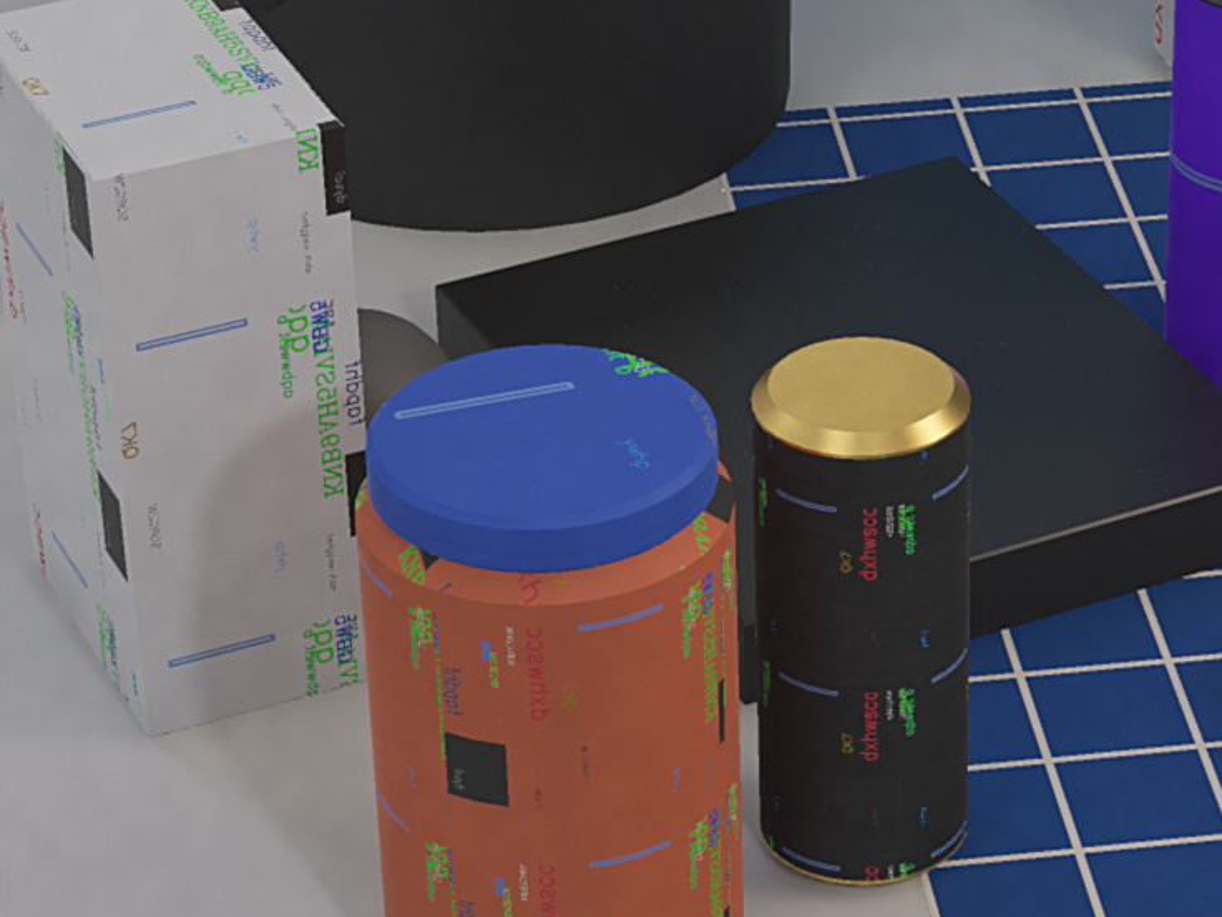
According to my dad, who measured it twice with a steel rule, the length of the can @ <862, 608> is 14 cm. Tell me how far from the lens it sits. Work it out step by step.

Real size ≈ 14.0 cm (your figure)
Edges: (860, 338), (860, 886)
Apparent size = 886 − 338 = 548 px
Focal length ≈ 4870 px
Depth = focal length × real size / apparent size = 4870 × 14.0 / 548 = 124.4 cm
